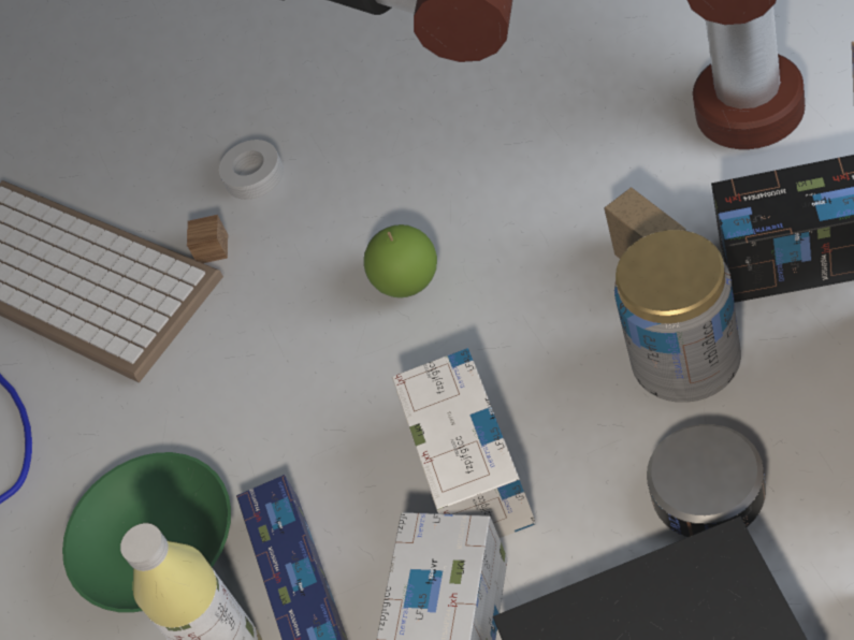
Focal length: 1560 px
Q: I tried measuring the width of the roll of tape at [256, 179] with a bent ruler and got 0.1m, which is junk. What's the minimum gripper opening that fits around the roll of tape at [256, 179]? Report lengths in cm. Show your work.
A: Depth ≈ 150.2 cm
Edge pixels: (223, 183), (278, 156)
Span in pixels = √((278 - 223)² + (183 - 156)²) = 61 px
Actual span = depth · span in pixels / focal length = 150.2 · 61 / 1560 = 5.9 cm
